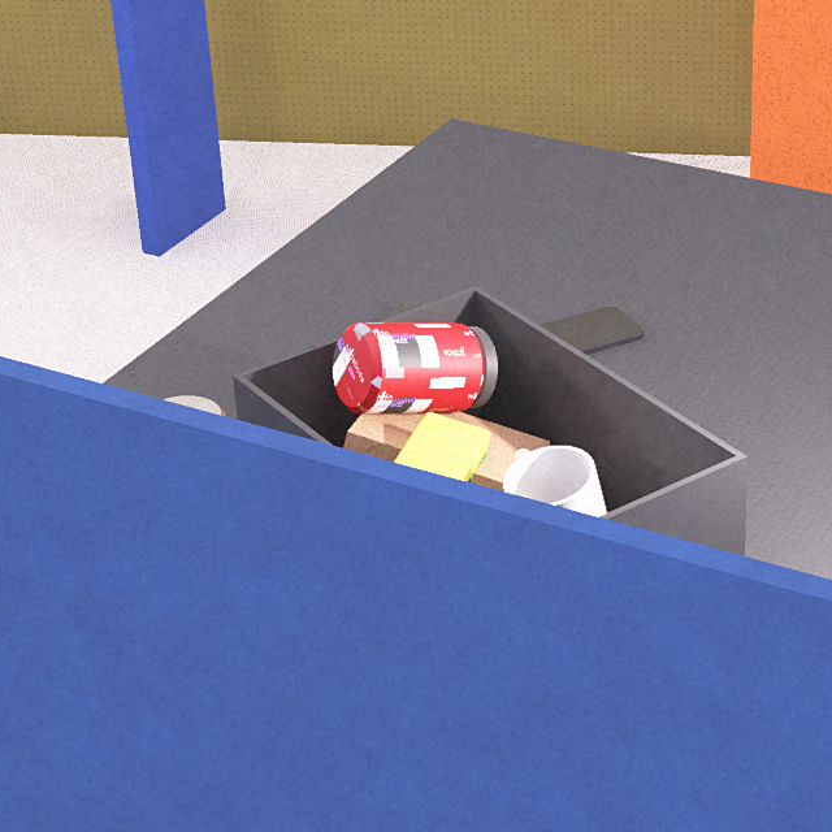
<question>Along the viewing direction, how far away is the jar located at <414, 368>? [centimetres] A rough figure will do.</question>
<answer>203</answer>
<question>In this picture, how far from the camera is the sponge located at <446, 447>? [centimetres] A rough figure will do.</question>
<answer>199</answer>
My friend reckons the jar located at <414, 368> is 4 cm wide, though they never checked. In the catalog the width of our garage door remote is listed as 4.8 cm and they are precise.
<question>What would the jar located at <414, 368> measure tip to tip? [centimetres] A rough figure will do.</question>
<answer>14</answer>
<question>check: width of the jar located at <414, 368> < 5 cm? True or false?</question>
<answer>false</answer>
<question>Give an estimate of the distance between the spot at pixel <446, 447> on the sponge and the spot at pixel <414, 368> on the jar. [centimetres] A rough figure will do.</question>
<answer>9</answer>
